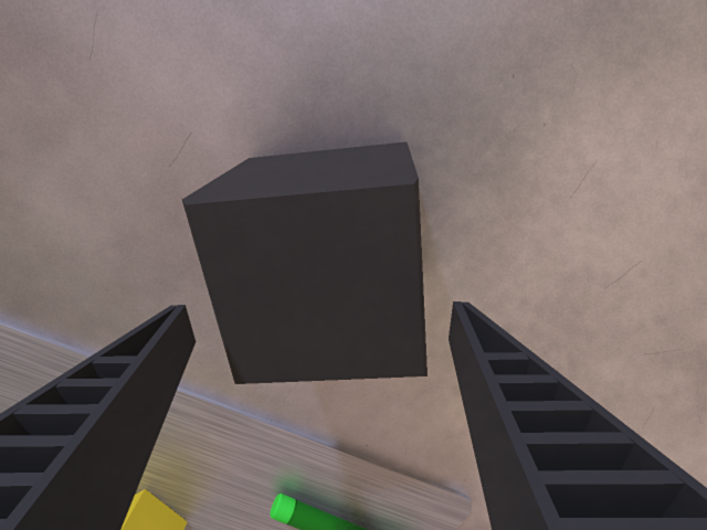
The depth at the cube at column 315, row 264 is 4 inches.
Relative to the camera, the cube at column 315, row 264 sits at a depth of 4 inches.
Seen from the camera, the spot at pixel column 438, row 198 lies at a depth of 6 inches.
